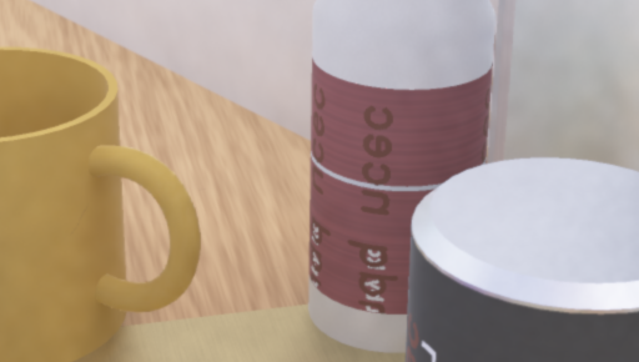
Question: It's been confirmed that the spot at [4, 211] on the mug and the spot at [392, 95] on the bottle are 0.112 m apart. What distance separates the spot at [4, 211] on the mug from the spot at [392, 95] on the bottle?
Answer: 0.112 m

